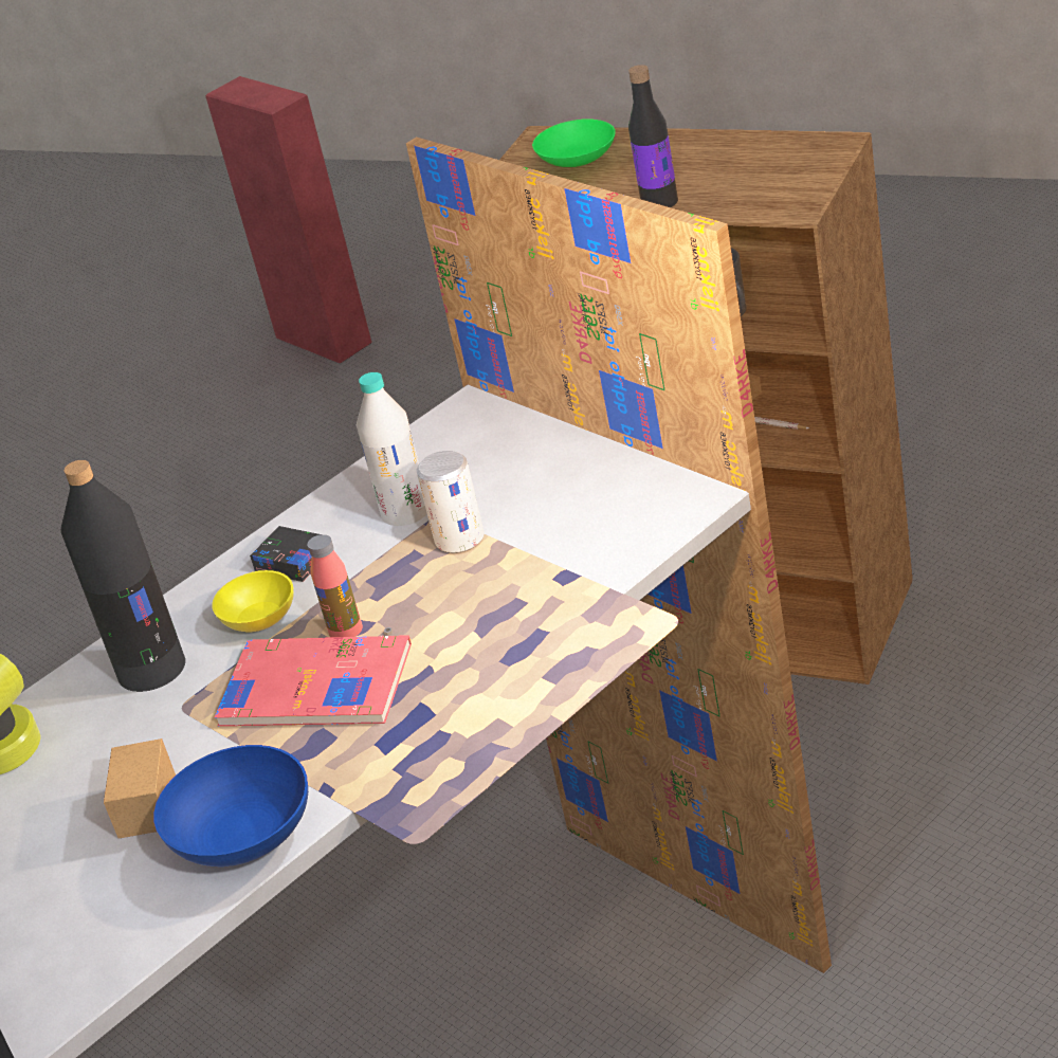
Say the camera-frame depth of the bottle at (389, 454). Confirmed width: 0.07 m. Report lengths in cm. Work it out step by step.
Actual size ≈ 7.0 cm (your figure)
Edges: (364, 455), (413, 442)
Size in pixels = √((413 − 364)² + (455 − 442)²) = 51 px
Focal length ≈ 2090 px
Depth = focal length × actual size ÷ size in pixels = 2090 × 7.0 ÷ 51 = 286.9 cm
